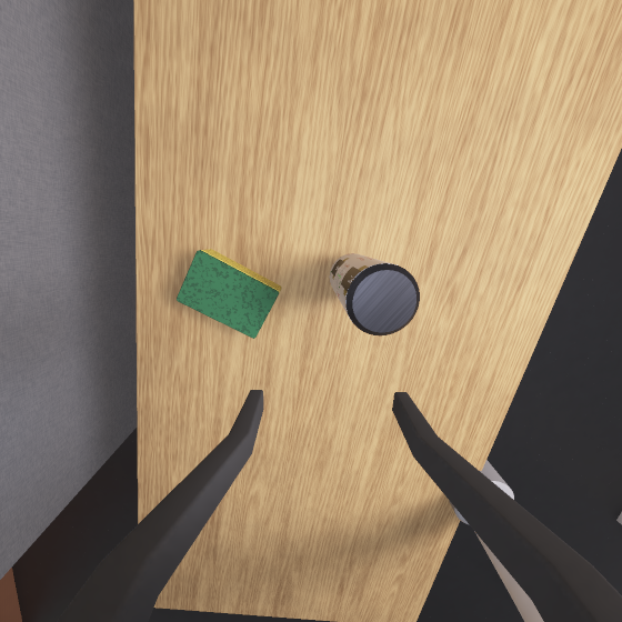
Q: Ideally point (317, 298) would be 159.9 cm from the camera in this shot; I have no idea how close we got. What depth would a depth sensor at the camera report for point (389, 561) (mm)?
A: around 443 millimetres
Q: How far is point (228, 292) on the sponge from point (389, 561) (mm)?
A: around 529 millimetres
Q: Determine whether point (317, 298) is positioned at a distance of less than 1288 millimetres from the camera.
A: yep
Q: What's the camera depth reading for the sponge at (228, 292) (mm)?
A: around 273 millimetres
